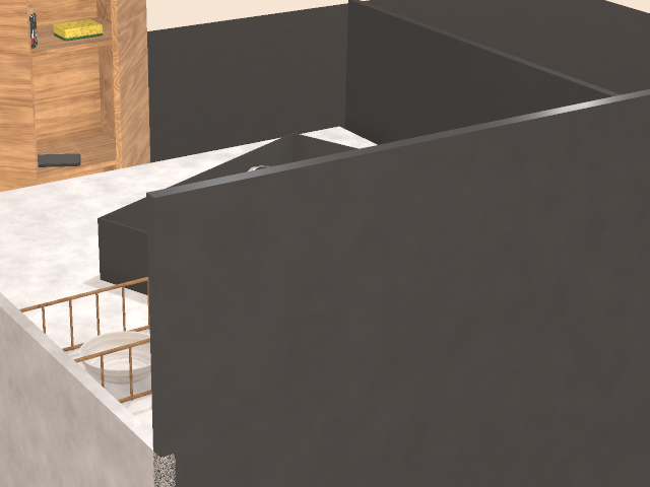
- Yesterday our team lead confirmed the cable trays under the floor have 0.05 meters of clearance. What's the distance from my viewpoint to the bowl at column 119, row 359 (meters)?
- About 2.34 meters
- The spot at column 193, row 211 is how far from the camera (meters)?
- About 1.73 meters
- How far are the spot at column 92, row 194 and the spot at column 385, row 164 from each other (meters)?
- About 1.28 meters
